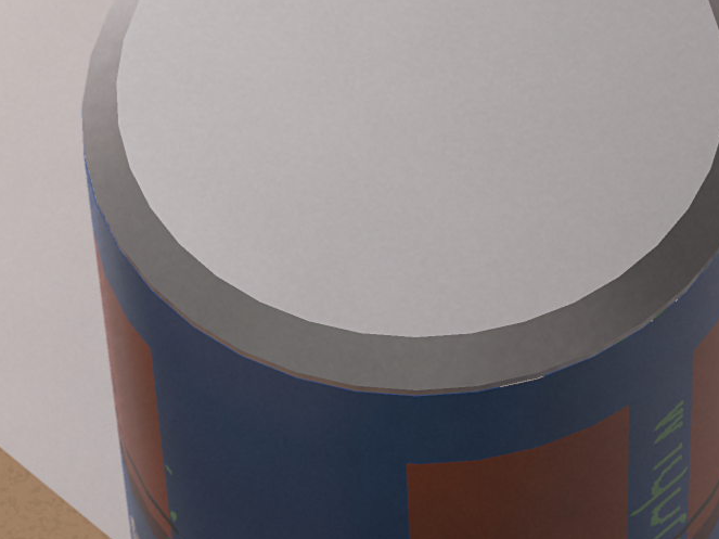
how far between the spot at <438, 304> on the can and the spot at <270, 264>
1.9 cm
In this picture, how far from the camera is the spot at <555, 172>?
59.9 cm
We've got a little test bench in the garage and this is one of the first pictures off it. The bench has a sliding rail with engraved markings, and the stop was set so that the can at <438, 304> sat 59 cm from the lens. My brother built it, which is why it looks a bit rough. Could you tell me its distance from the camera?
59 cm
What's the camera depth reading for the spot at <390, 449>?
59.9 cm
